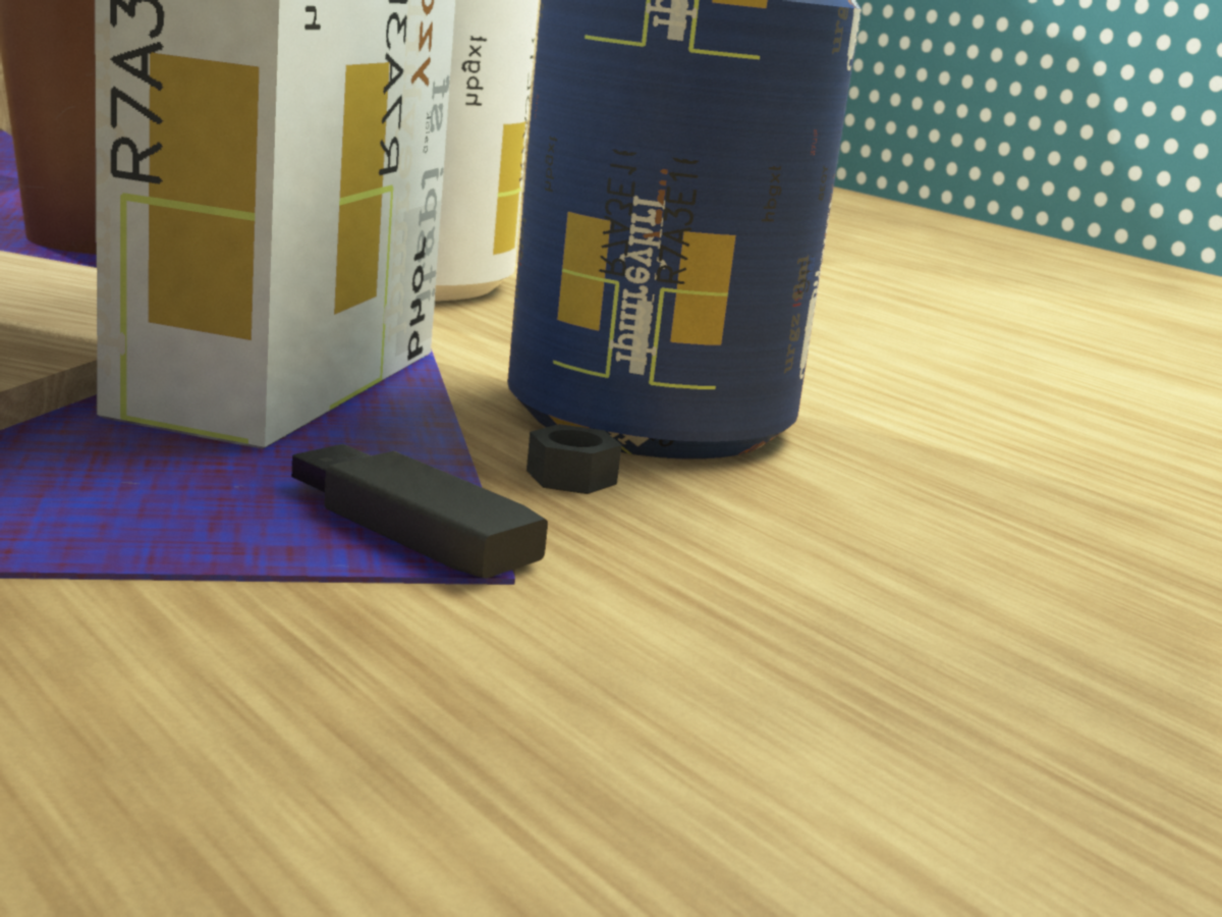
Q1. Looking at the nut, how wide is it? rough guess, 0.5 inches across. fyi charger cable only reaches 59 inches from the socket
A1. approximately 0.7 inches

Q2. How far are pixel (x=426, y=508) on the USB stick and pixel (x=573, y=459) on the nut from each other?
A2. approximately 1.9 inches

